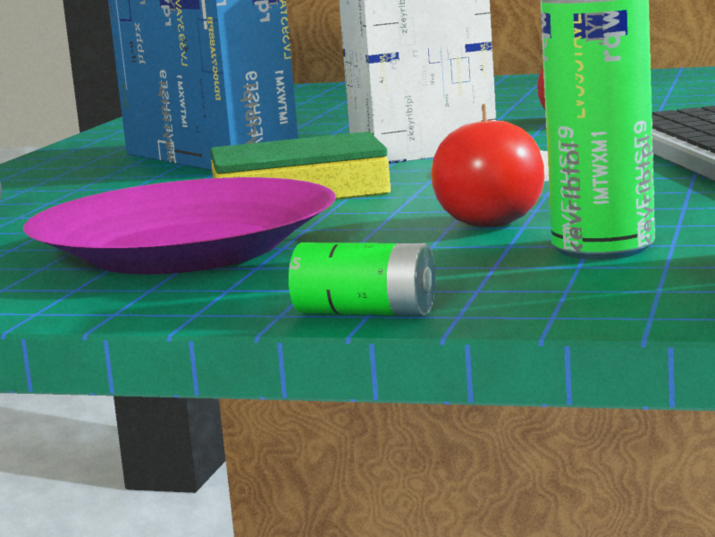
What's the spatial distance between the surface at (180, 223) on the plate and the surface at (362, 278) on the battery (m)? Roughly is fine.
0.25 m.
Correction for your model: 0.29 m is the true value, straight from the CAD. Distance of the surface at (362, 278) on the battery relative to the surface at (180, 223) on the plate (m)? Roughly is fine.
0.29 m.
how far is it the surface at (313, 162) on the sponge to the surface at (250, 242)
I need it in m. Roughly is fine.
0.19 m.
